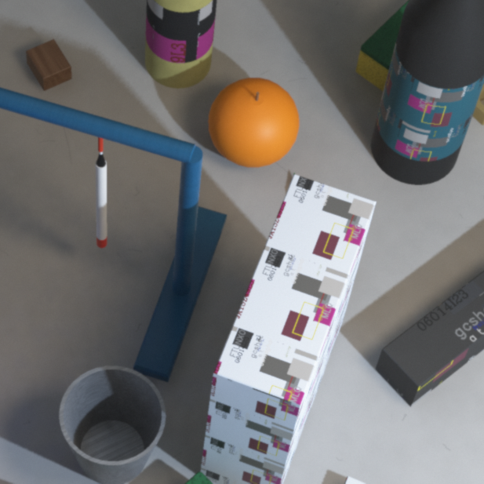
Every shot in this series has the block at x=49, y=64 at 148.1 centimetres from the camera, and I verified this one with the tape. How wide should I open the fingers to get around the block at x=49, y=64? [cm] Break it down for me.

Depth: about 148.1 cm (given)
Edges: (34, 73), (63, 56)
Apparent size = sqrt((63 - 34)^2 + (73 - 56)^2) = 34 px
Focal length: about 1660 px
True size = depth * apparent size / focal length = 148.1 * 34 / 1660 = 3.0 cm
